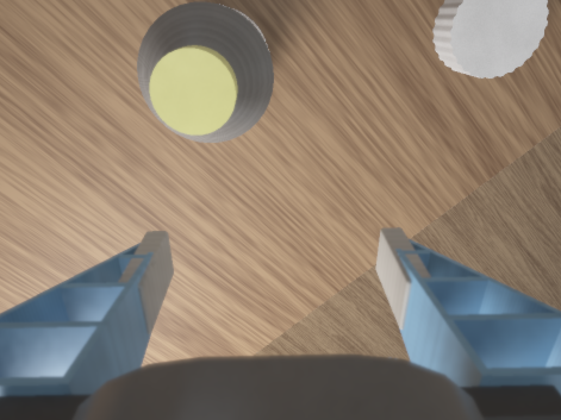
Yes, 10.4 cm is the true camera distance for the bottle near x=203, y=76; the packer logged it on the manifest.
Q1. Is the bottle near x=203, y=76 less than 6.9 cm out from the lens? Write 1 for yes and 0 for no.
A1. 0

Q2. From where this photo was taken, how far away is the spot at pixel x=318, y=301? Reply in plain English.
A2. The distance between the lens and the spot at pixel x=318, y=301 is 27.1 cm.

